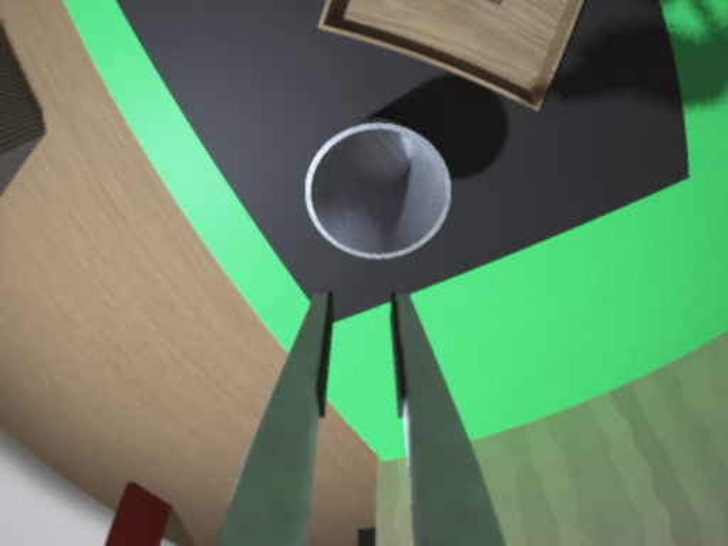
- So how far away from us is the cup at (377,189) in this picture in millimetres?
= 277
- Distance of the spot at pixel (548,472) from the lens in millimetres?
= 395
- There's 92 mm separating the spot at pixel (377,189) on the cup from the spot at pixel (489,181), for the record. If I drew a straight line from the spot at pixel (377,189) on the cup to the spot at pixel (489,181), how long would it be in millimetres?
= 92
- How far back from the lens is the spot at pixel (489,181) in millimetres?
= 281
